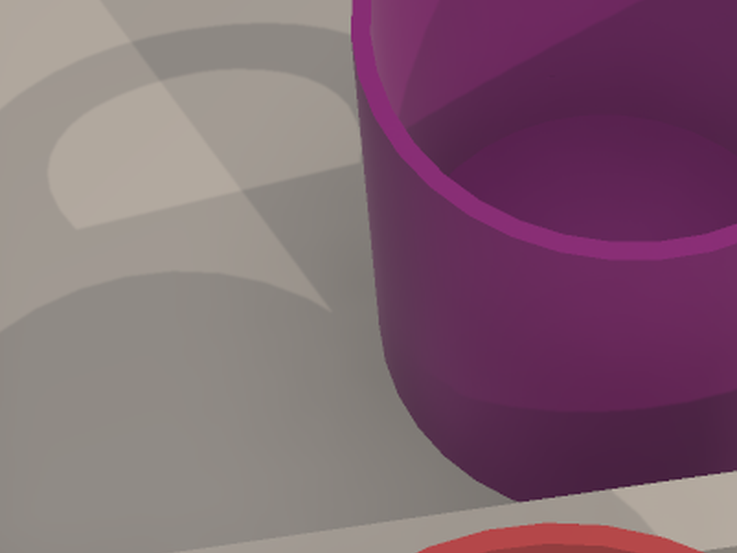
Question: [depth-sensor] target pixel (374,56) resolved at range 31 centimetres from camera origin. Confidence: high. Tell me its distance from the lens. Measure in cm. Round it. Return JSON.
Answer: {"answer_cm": 31}

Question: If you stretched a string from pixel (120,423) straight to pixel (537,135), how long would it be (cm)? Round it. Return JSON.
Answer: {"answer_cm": 8}

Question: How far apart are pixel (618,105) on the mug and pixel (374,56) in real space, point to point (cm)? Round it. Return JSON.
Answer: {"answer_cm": 9}

